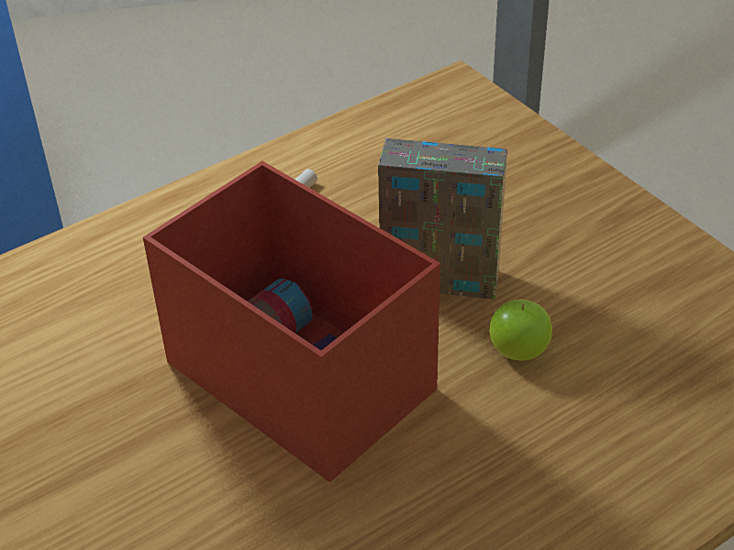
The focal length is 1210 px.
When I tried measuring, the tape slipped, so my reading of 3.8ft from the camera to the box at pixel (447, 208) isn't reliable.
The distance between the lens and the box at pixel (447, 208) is 5.2ft.
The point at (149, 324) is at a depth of 5.5ft.
